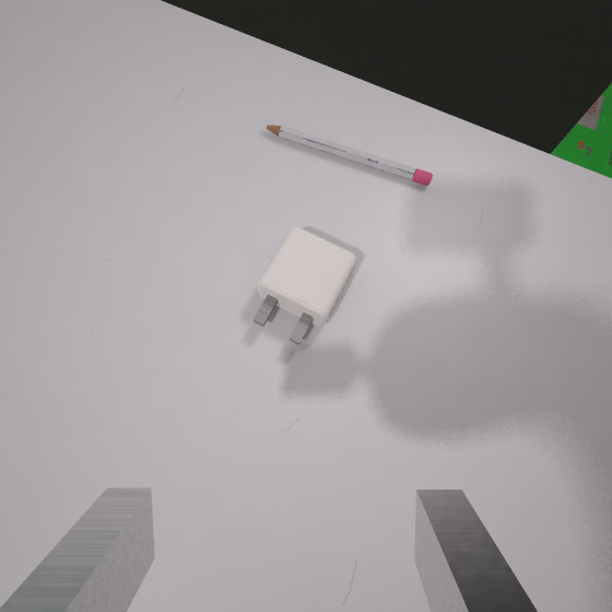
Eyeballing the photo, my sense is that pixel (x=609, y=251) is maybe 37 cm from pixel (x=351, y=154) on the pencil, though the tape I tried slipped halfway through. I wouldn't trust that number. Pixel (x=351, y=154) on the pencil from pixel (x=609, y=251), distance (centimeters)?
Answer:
As the crow flies, pixel (x=351, y=154) on the pencil to pixel (x=609, y=251) is 17.8 cm.
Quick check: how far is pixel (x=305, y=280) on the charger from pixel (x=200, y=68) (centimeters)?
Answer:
As the crow flies, pixel (x=305, y=280) on the charger to pixel (x=200, y=68) is 19.1 cm.
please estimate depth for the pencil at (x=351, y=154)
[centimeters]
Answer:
The z-distance from the camera to the pencil at (x=351, y=154) is 28.9 cm.
